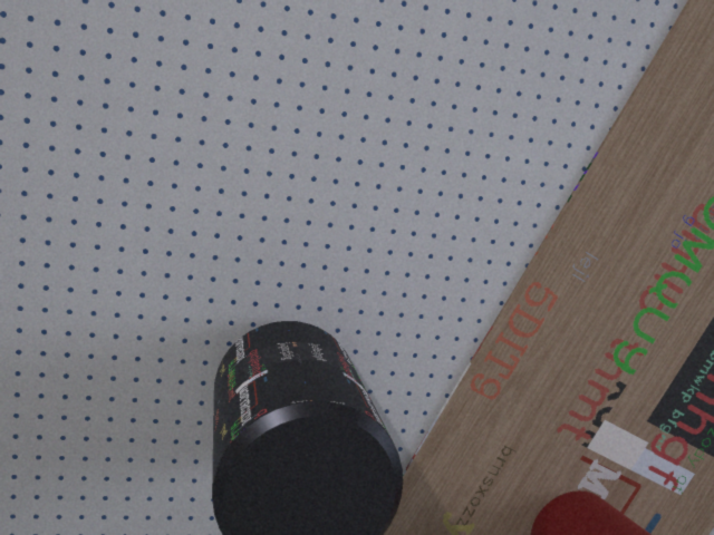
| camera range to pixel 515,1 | 0.346 m |
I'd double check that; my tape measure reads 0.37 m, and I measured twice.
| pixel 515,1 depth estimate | 0.37 m |
